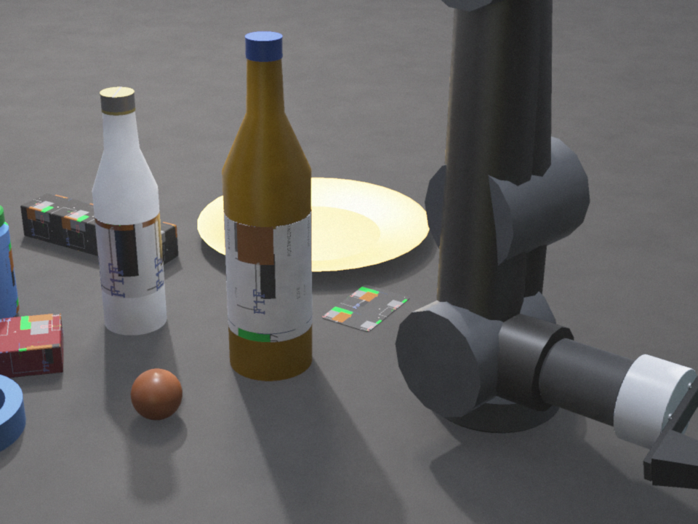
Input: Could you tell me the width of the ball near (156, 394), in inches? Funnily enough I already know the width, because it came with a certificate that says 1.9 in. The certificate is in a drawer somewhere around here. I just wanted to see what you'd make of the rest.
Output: 1.9 in
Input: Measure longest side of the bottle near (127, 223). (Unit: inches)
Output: 10.8 in
